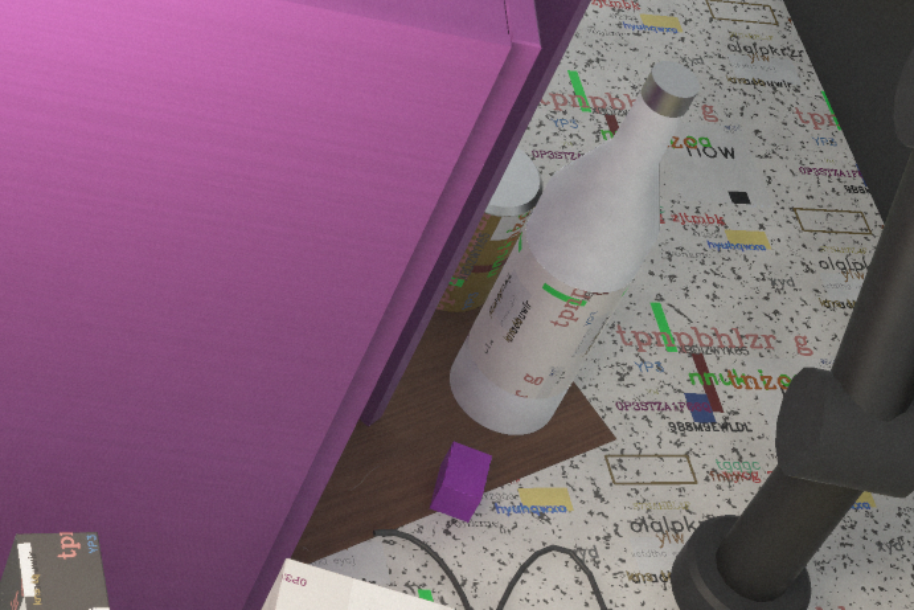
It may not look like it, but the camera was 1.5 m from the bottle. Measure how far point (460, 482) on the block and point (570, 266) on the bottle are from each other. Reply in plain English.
0.17 m
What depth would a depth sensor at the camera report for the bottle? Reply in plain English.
The depth is 1.5 m.
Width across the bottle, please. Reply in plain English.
0.08 m
